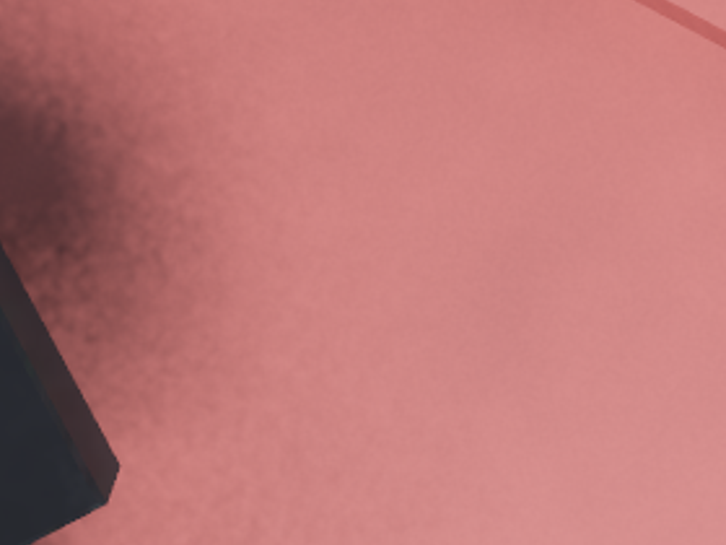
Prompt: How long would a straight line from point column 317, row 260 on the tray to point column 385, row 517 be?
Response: Roughly 36 millimeters

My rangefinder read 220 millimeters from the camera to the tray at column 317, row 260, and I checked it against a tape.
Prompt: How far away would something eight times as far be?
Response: 1760 millimeters

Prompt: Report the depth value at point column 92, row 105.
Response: Roughly 216 millimeters

